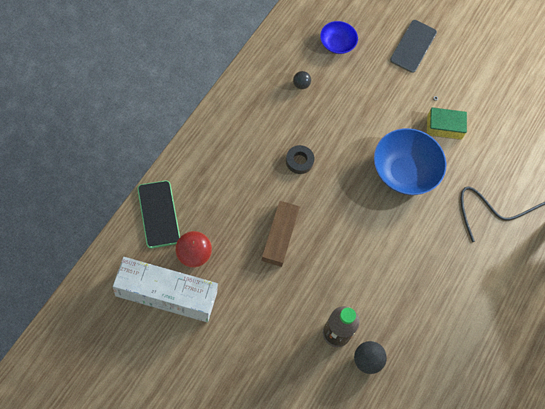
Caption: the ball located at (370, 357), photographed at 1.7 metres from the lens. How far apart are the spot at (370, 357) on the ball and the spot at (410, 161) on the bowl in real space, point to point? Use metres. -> 0.5
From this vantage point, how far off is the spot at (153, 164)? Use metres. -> 1.9
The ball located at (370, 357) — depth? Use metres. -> 1.7
